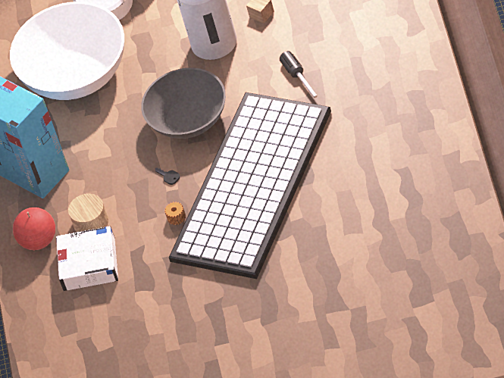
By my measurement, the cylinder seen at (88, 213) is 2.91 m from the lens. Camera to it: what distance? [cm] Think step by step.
Distance from the camera = 291.0 cm (your figure)
There's nothing to calculate: the depth is 291.0 cm.
